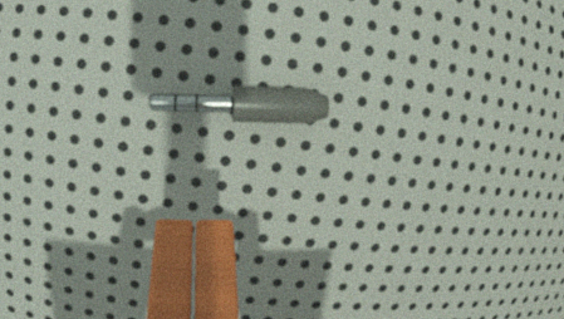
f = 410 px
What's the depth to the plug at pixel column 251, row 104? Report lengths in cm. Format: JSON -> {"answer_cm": 14}
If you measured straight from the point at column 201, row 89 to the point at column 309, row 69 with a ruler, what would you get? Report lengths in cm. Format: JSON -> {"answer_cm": 4.1}
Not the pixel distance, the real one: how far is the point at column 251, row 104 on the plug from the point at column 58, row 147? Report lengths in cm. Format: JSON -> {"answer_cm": 7.8}
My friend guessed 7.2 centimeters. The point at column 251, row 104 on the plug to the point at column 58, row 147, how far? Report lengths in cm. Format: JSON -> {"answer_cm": 7.8}
